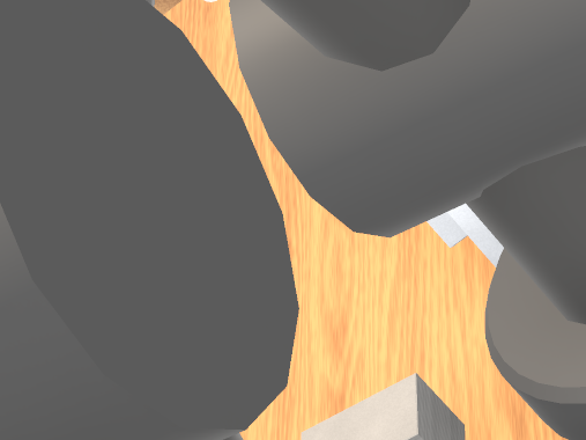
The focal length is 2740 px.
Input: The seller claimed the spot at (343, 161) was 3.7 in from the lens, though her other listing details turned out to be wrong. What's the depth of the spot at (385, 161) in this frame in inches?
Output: ~34.6 in.
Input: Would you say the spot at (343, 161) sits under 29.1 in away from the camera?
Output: No.
